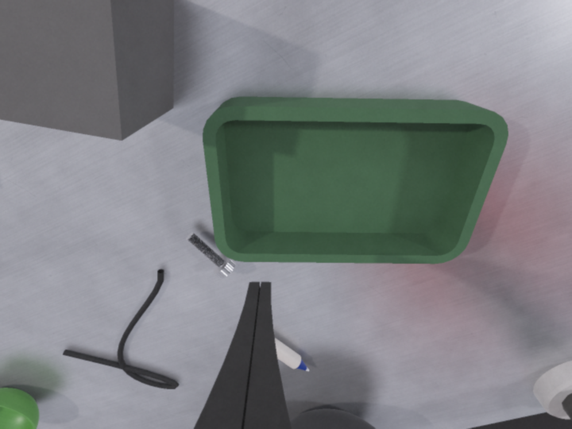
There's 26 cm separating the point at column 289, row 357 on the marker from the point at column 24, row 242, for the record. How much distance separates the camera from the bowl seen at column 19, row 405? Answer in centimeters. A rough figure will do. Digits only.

34

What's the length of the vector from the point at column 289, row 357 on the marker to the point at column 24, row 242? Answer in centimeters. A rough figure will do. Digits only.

26

